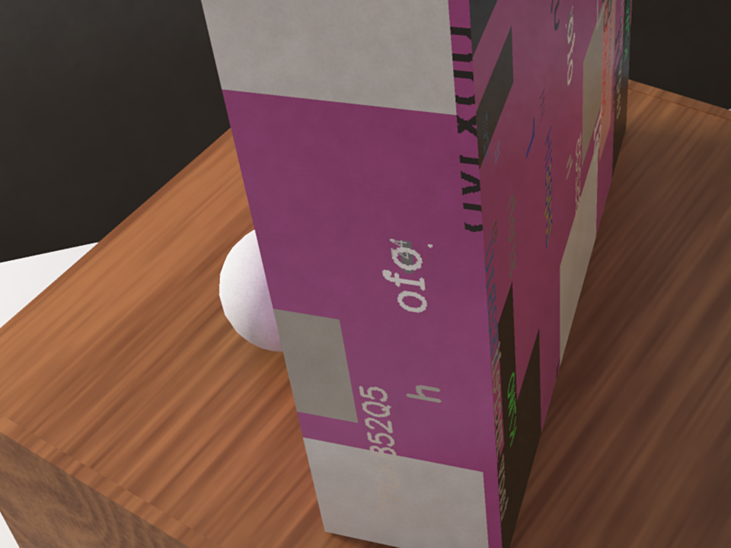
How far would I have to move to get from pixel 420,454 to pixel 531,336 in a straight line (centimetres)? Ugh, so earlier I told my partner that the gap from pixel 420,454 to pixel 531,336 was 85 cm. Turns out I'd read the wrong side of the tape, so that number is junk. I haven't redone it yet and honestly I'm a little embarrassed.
Around 4.6 cm.

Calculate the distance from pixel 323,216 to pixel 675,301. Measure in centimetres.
Around 18.7 cm.

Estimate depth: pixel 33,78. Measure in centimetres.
Around 106.3 cm.

